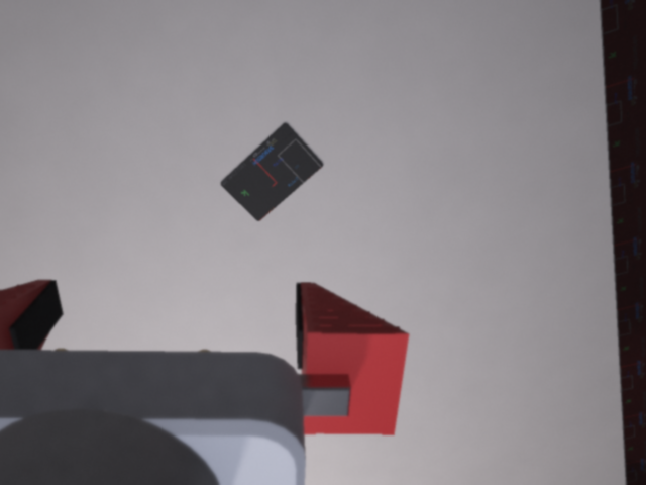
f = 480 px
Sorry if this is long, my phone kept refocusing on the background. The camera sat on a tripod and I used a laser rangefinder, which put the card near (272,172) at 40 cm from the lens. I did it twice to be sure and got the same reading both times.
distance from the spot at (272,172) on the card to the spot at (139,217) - 12.5 cm
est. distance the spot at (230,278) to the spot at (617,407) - 42.7 cm
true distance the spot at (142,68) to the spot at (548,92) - 31.6 cm
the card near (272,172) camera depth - 40 cm
